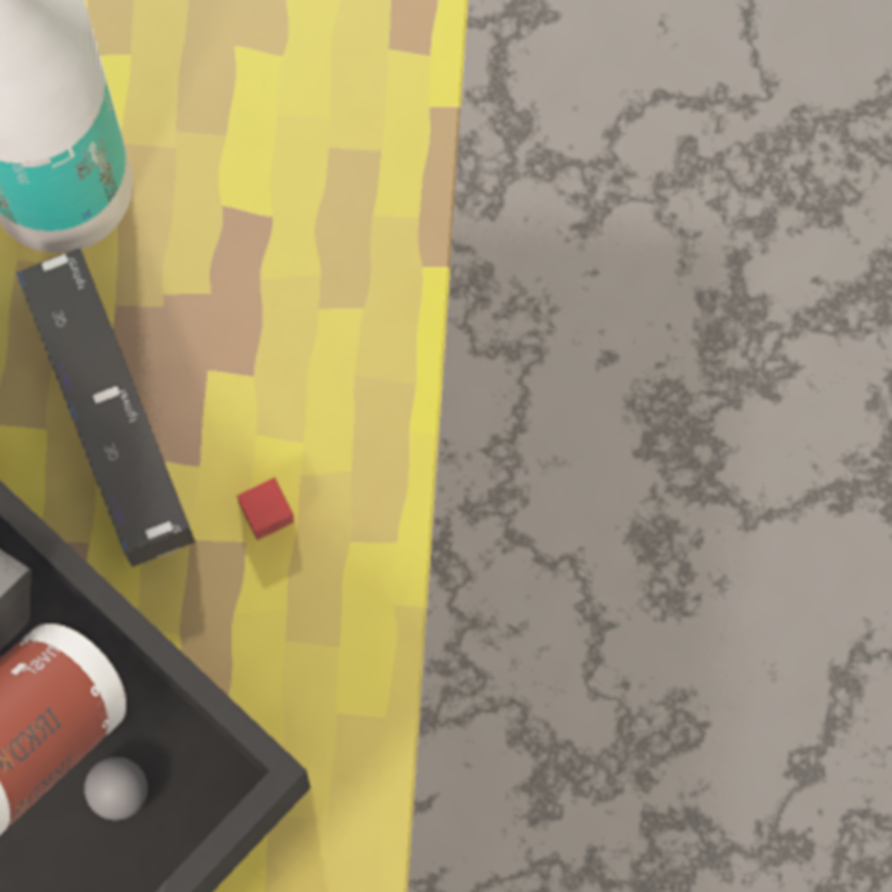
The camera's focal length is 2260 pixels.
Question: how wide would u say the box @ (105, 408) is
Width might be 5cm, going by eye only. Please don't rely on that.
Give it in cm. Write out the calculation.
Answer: Distance: about 129.8 cm
Opposite edges: (73, 420), (138, 394)
Size in pixels = sqrt((138 - 73)^2 + (420 - 394)^2) = 70 px
Actual size = distance * size in pixels / focal length = 129.8 * 70 / 2260 = 4.0 cm
